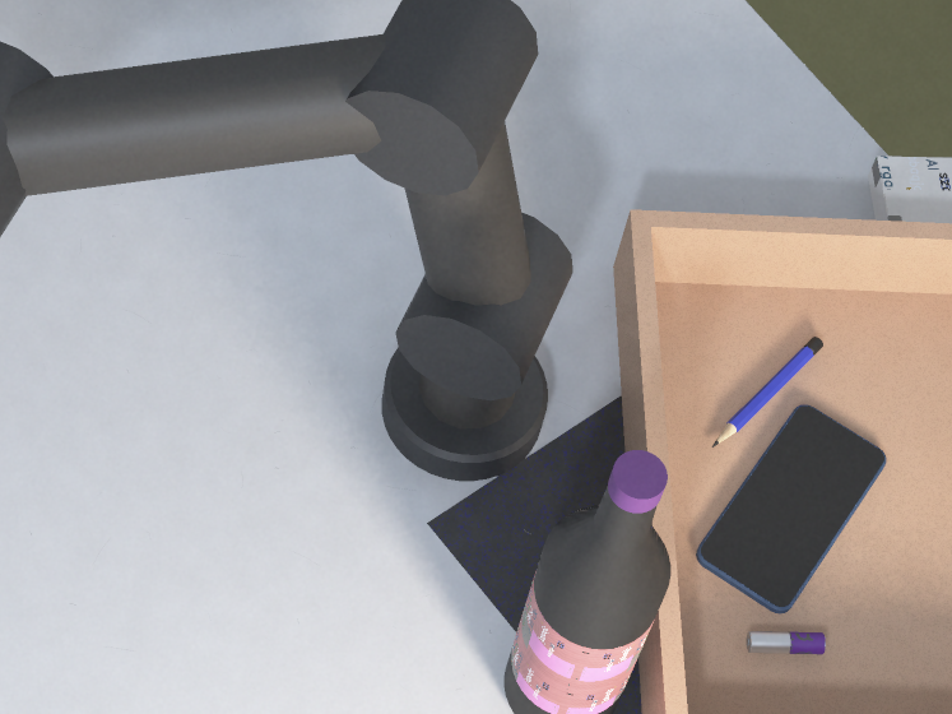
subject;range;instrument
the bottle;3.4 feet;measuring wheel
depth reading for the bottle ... 3.4 feet
